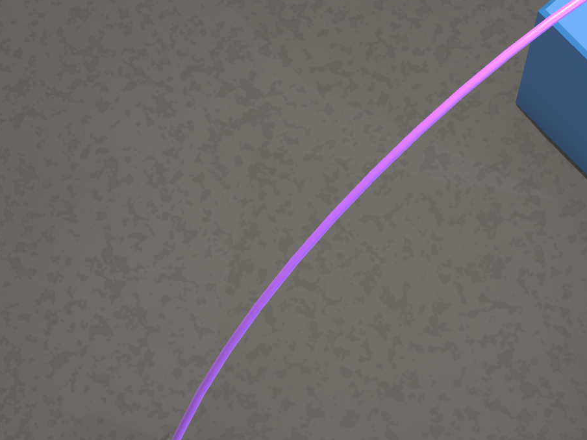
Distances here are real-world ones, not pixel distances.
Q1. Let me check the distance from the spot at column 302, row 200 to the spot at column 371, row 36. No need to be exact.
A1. 8cm.

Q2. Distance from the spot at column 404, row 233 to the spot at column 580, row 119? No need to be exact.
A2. 10cm.

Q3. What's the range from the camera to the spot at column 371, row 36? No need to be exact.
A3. 111cm.

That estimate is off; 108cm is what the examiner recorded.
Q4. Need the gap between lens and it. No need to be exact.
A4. 108cm.

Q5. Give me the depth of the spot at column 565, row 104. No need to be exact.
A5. 102cm.

